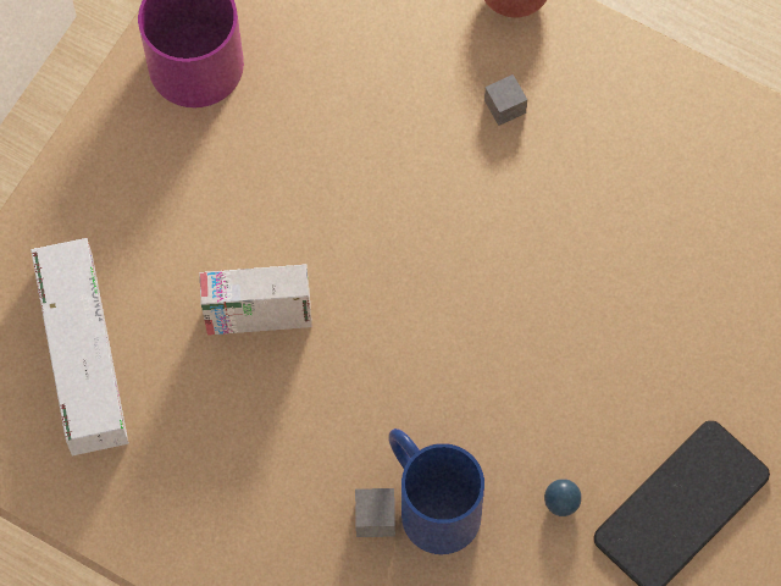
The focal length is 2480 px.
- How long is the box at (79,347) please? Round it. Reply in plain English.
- About 18 cm.
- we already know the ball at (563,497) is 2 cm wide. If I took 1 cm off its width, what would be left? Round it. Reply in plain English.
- Going by the figure you gave, it's 1 cm.
